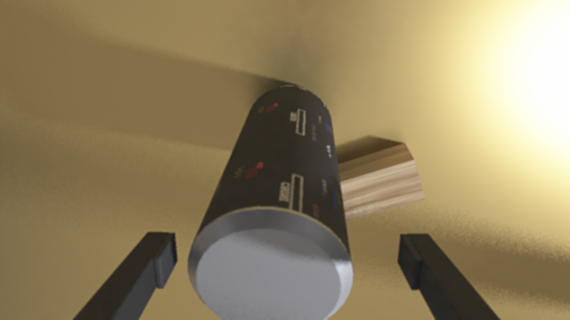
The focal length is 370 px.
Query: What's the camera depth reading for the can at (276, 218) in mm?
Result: 104
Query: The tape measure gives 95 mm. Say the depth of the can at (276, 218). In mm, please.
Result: 95
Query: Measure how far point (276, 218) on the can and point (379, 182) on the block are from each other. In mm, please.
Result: 120
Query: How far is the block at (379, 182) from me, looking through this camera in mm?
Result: 202
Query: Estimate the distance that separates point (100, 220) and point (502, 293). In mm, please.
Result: 289
